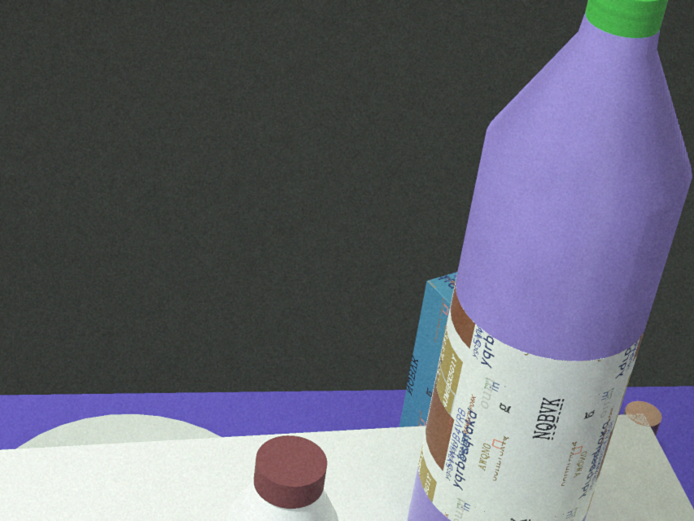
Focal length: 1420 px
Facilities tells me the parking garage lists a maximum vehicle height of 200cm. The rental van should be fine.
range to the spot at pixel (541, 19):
310.4cm
